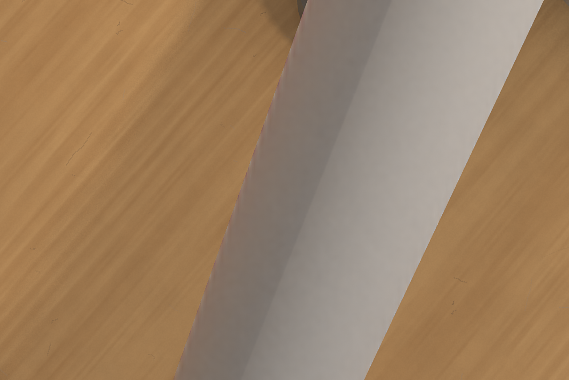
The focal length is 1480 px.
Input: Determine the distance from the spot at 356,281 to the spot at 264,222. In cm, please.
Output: Looks like 3.3 centimetres.
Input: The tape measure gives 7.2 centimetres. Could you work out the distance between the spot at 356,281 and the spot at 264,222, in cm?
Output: I get 7.2 centimetres.
